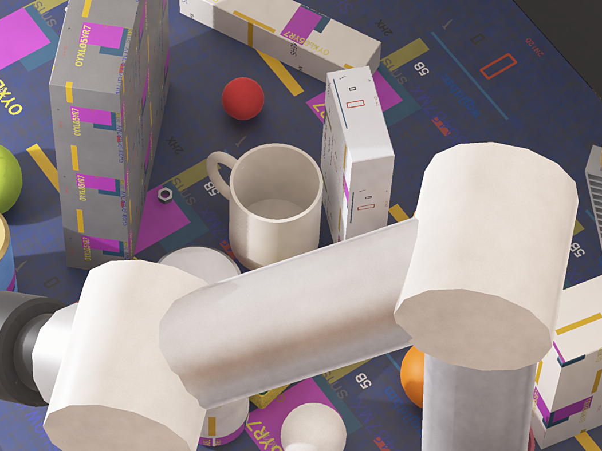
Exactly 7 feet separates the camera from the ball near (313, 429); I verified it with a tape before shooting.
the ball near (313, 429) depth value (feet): 7
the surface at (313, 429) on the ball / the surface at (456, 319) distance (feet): 2
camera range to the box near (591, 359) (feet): 7
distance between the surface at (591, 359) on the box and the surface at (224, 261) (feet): 1
